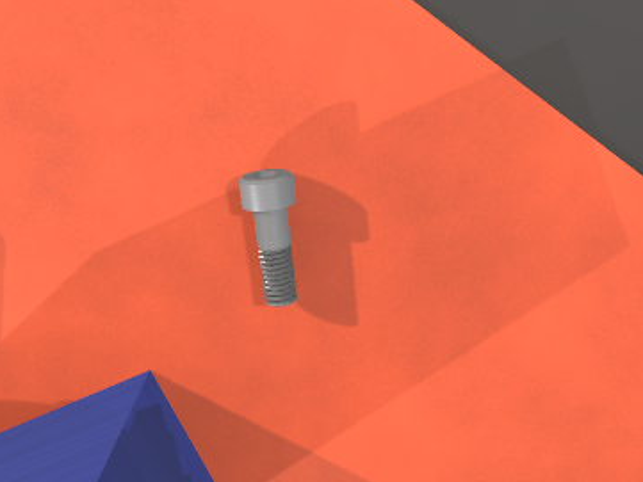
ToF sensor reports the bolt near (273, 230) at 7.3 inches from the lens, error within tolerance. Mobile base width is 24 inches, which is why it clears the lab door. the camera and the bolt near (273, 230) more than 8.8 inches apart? No.
